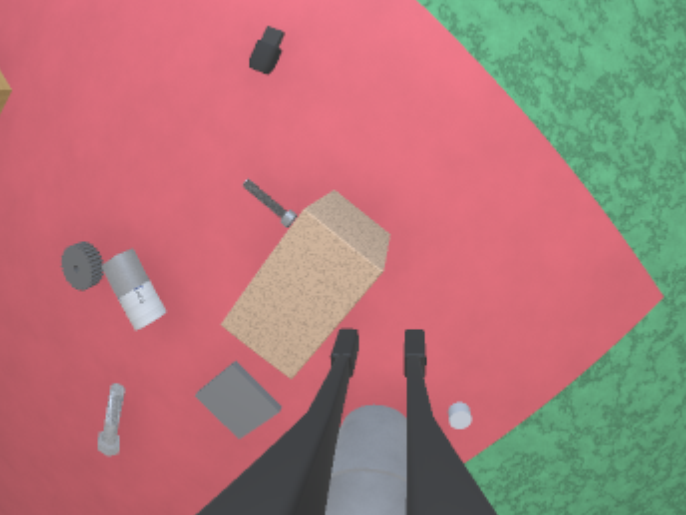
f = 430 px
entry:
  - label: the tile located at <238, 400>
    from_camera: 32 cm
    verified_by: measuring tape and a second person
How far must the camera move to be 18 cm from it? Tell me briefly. That would be 14 cm.
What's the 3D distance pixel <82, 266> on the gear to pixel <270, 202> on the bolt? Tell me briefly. I get 16.9 cm.
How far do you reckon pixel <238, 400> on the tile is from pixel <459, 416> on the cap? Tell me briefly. I get 16.7 cm.
